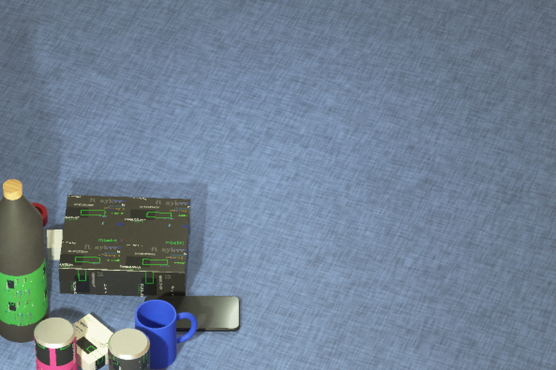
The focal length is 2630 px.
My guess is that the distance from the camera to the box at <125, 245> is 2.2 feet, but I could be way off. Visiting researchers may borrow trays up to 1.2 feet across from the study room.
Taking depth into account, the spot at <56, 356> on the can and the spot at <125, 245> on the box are 1 foot apart.
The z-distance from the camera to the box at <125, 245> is 14.2 feet.
